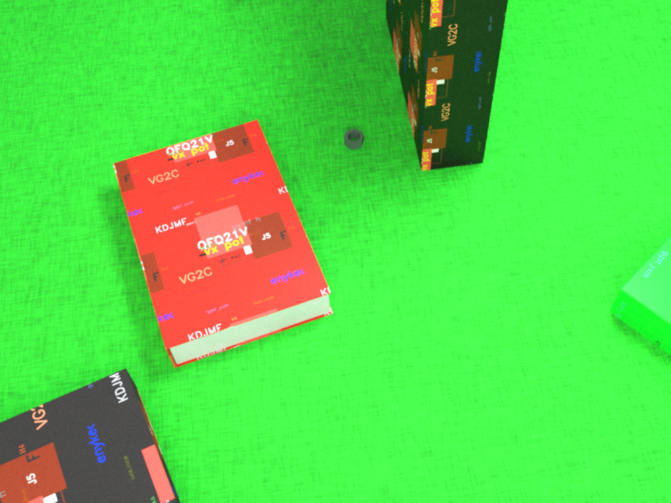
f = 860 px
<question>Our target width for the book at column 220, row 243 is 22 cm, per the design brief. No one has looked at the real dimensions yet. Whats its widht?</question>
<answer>12.8 cm.</answer>
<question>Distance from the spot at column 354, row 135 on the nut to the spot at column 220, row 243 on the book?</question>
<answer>17.2 cm.</answer>
